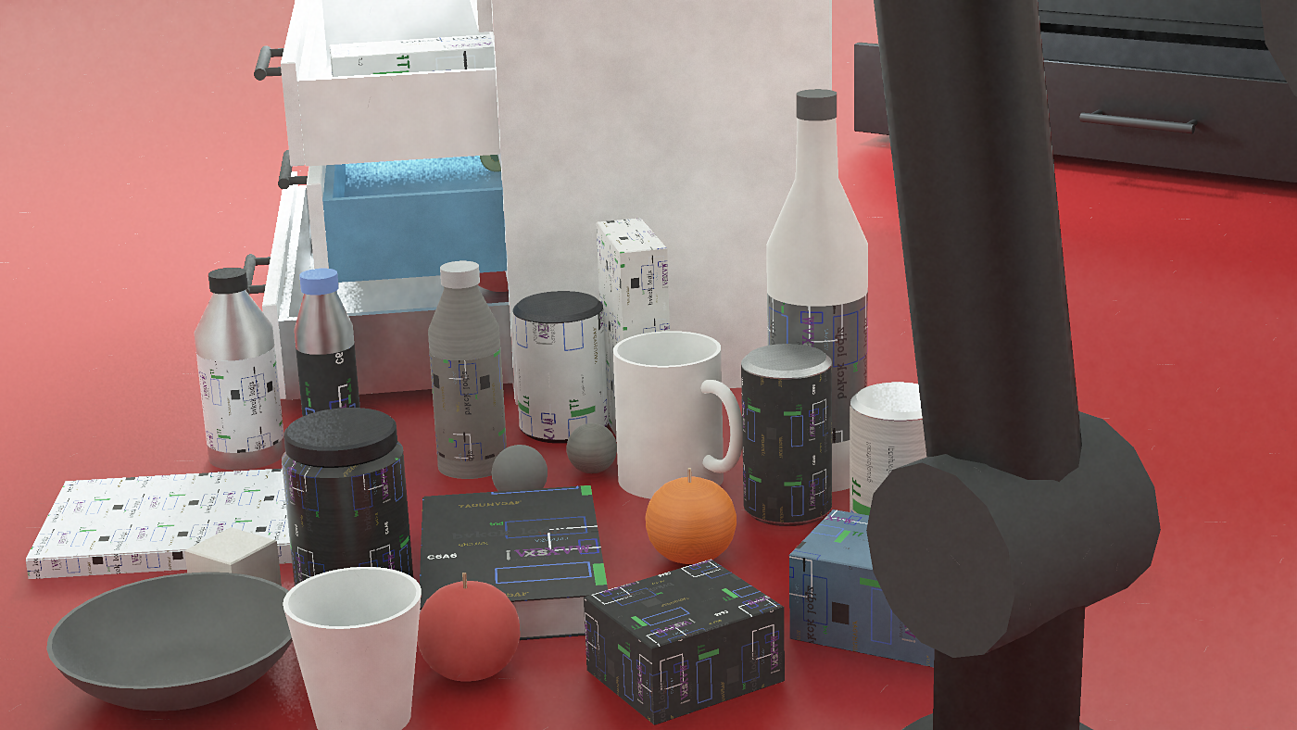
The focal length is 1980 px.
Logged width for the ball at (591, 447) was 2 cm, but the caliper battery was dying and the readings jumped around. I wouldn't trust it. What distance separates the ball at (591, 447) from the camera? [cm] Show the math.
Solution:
Real size ≈ 3.8 cm
Edges: (567, 448), (616, 448)
Size in the image = 616 - 567 = 49 px
Distance = focal length · real size / size in the image = 1980 · 3.8 / 49 = 153.6 cm
